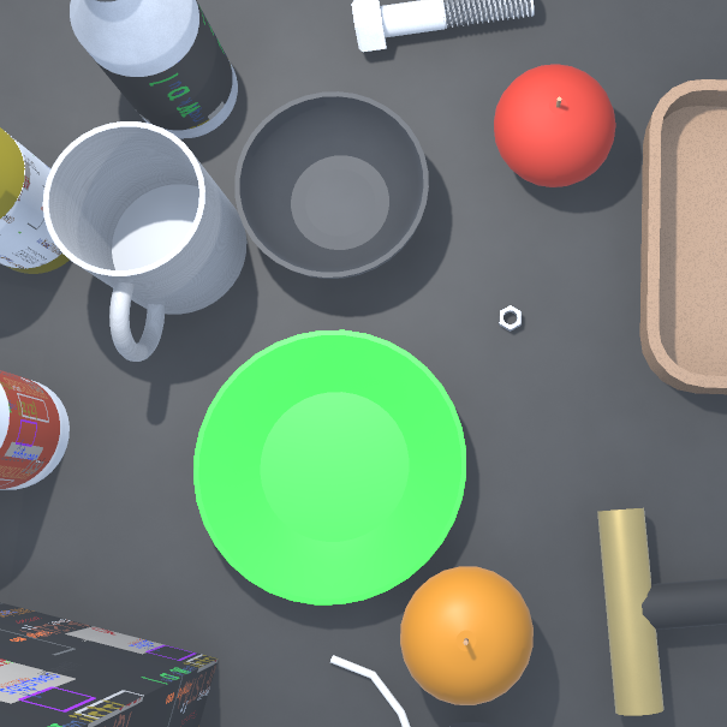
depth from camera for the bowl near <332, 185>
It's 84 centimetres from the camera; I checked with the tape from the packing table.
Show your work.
Depth ~ 84.0 cm, as given
So the depth is 84.0 cm.
